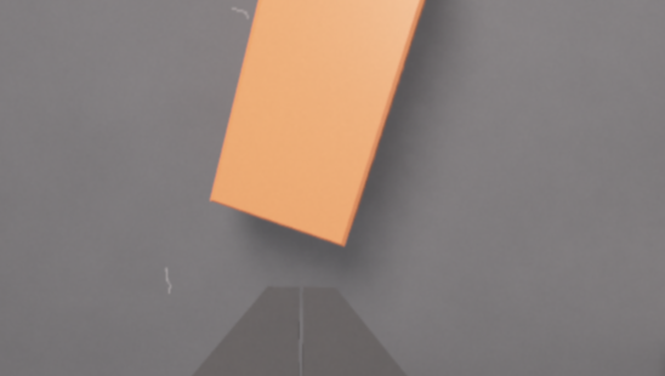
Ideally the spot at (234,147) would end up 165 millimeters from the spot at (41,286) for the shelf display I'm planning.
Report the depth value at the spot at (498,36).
Approximately 271 millimeters.
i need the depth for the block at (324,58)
Approximately 251 millimeters.
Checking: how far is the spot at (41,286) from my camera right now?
Approximately 344 millimeters.
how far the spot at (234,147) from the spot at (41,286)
Approximately 136 millimeters.
